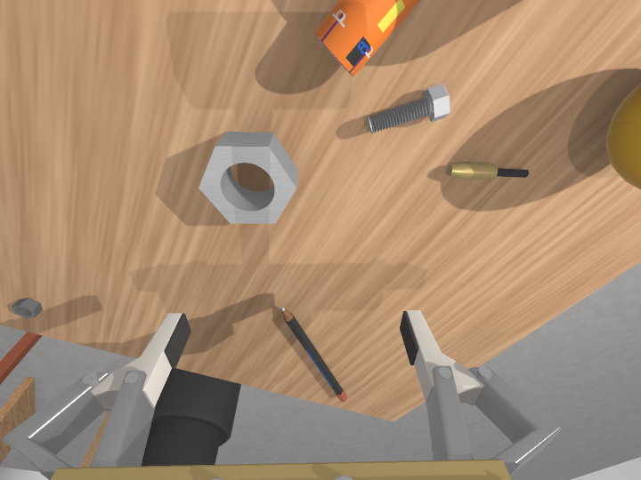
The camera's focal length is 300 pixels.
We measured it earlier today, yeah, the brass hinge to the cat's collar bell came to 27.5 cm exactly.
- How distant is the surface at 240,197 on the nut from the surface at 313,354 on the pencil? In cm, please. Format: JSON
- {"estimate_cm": 14.6}
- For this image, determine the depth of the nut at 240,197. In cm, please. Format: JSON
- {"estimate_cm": 15}
